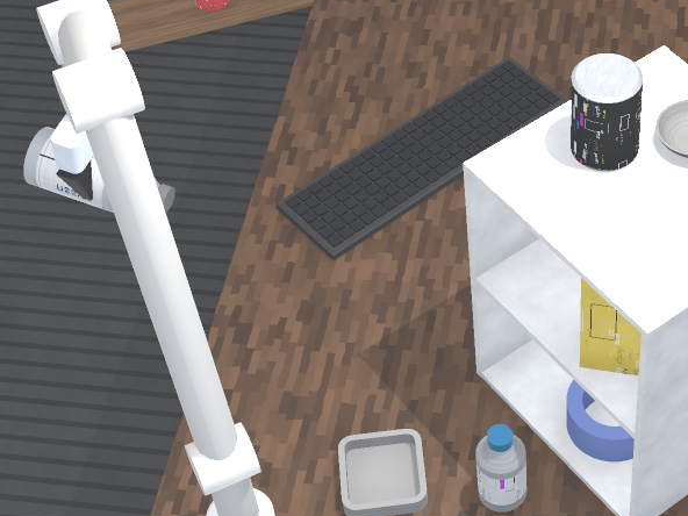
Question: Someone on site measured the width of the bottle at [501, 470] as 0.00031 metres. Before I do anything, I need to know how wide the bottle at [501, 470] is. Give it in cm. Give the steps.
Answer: 0.00031 metres can't be right, so I'll go by the picture.
Distance from the camera ≈ 181.4 cm
Edge pixels: (477, 468), (525, 468)
Size in pixels = 525 - 477 = 48 px
Focal length ≈ 1580 px
Actual size = distance from the camera · size in pixels / focal length = 181.4 · 48 / 1580 = 5.5 cm
